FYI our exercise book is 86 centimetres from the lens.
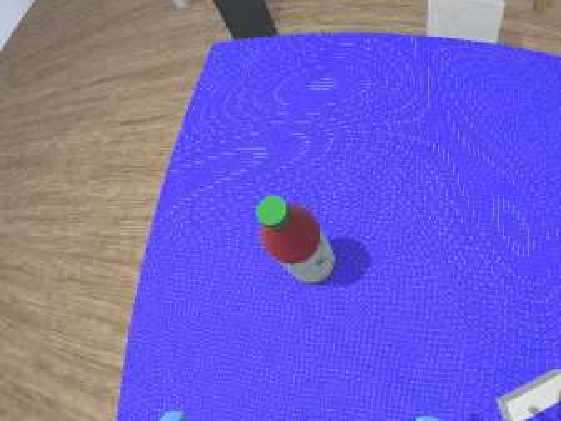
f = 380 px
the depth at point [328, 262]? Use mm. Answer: 485 millimetres
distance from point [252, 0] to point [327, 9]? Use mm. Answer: 517 millimetres
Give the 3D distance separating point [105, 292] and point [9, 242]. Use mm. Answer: 1096 millimetres
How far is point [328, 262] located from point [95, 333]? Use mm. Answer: 1629 millimetres
